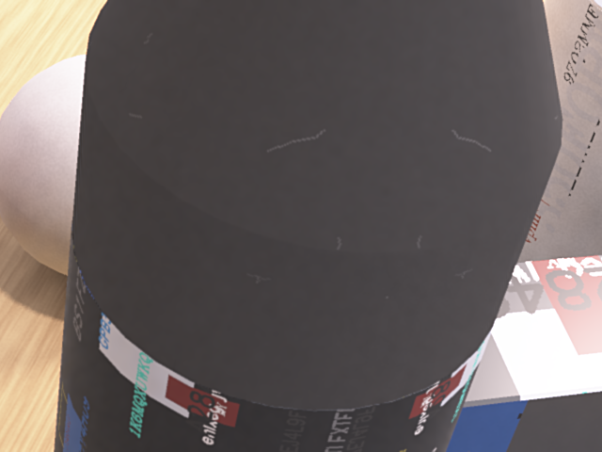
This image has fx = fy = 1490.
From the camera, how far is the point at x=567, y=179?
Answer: 0.44 meters
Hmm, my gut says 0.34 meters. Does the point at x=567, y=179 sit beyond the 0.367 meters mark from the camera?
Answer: Yes
